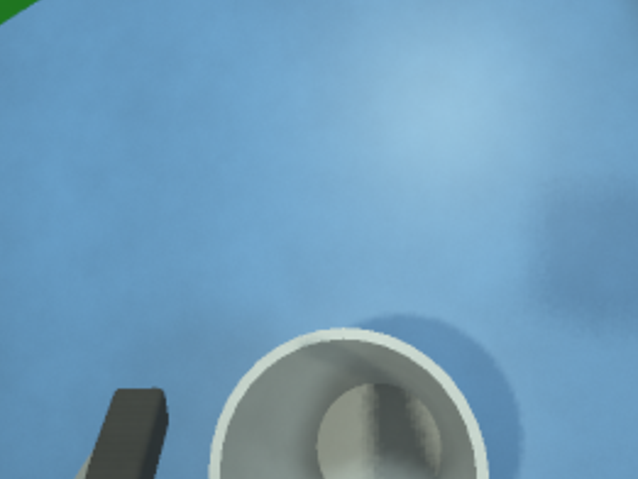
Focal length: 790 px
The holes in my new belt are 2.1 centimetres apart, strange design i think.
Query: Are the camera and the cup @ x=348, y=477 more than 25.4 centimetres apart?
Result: yes
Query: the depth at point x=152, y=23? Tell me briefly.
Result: The camera depth at point x=152, y=23 is 35.5 centimetres.
